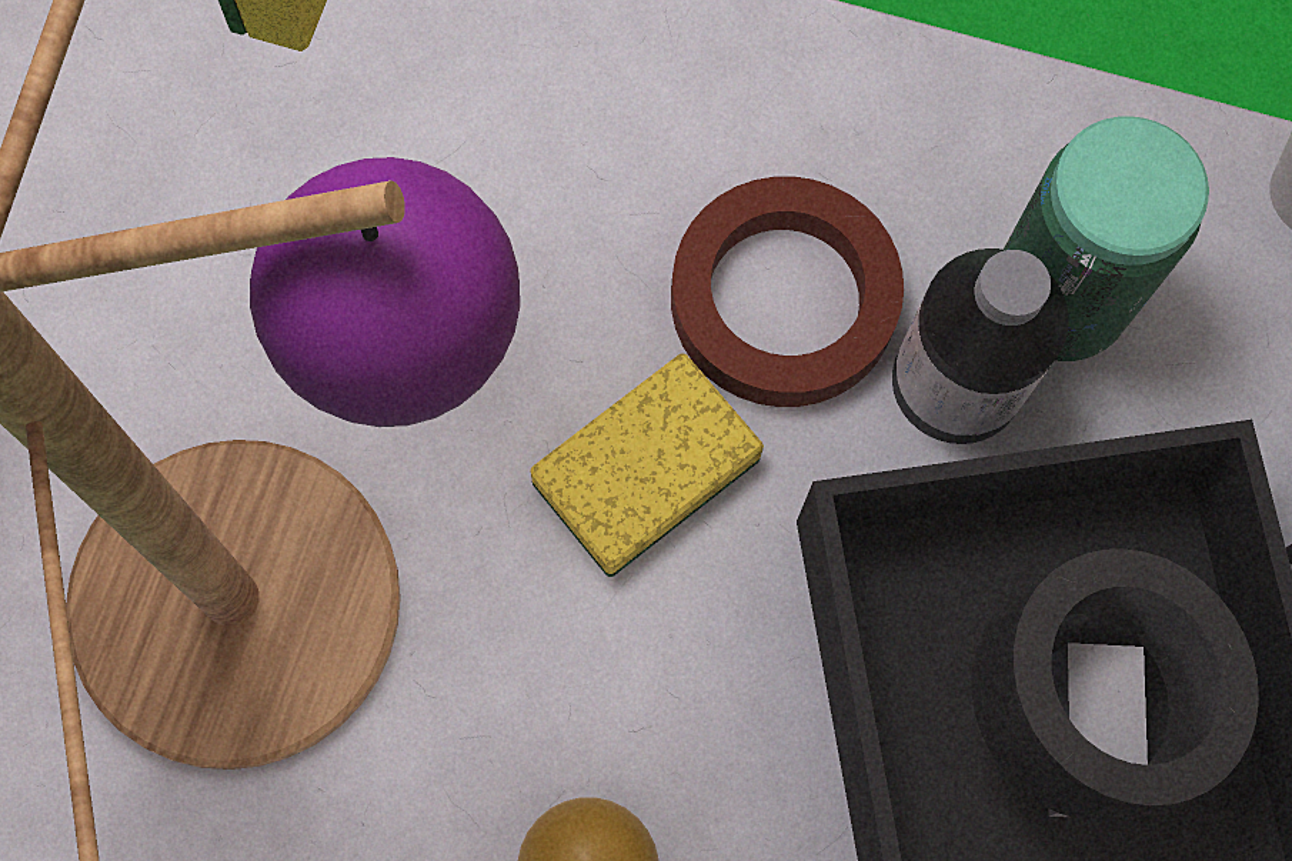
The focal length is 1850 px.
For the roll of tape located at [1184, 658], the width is 11.9 cm.
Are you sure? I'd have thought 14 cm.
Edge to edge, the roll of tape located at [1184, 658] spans 11.9 cm.
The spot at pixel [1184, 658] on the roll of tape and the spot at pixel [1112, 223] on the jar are 19.3 cm apart.
